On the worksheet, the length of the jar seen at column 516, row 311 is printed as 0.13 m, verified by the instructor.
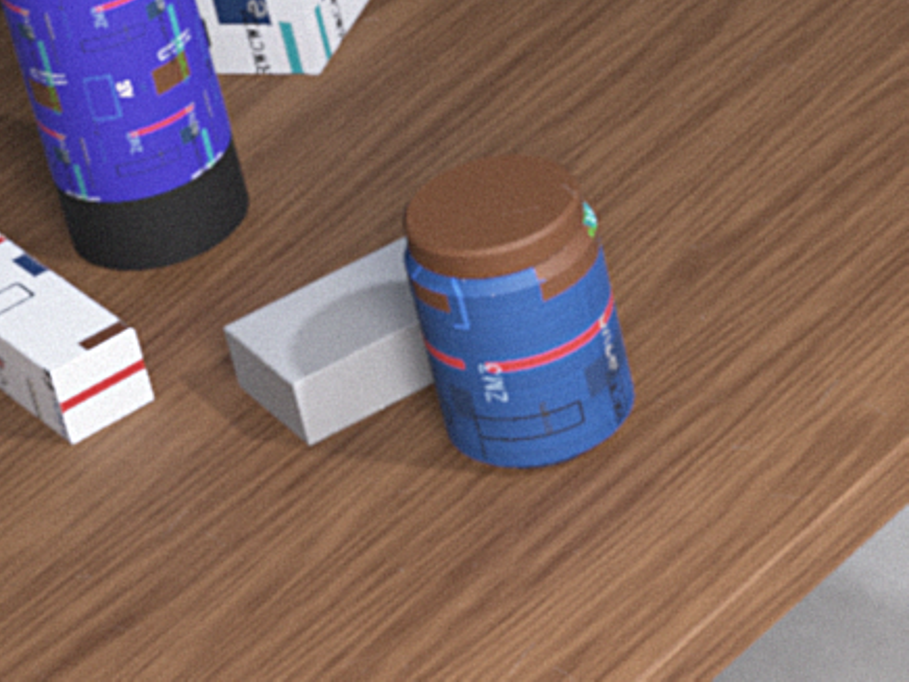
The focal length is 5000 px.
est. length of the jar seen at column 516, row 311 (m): 0.13
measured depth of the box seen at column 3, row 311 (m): 2.21
